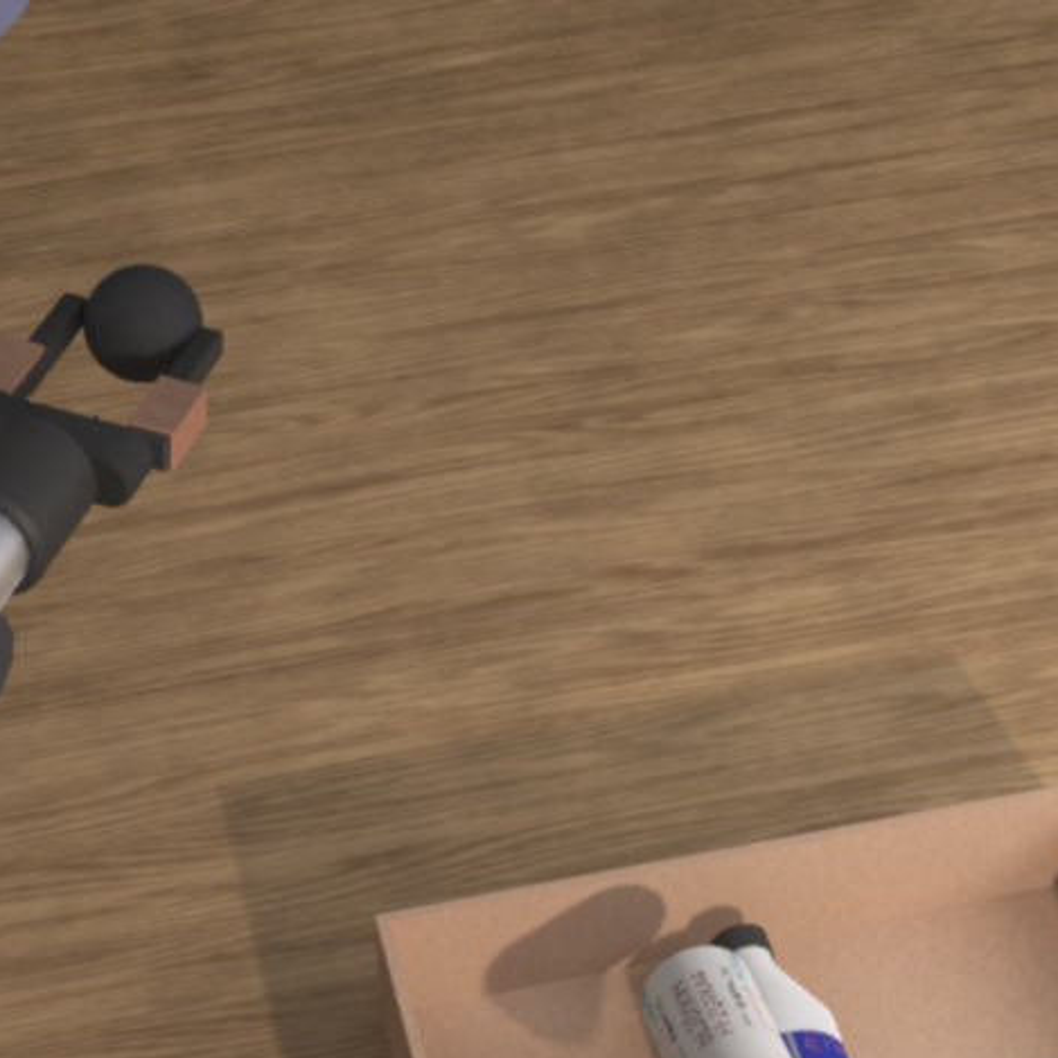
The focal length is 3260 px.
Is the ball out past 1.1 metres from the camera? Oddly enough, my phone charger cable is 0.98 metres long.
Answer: yes
